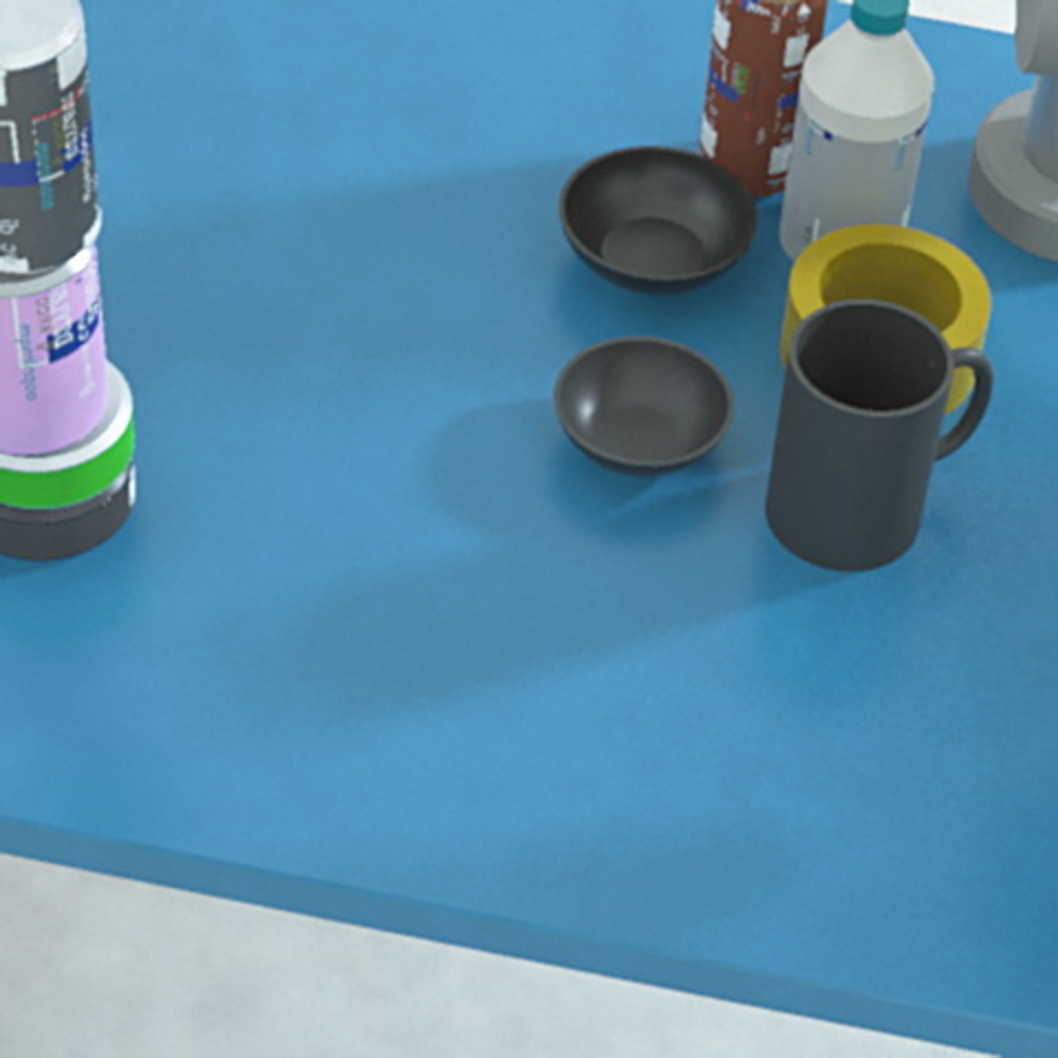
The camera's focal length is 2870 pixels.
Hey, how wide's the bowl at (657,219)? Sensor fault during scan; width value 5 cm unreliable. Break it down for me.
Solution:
Depth ≈ 156.1 cm
Opposite edges: (560, 220), (757, 220)
Span in the image = 757 - 560 = 197 px
Actual span = depth * span in the image / focal length = 156.1 * 197 / 2870 = 10.7 cm
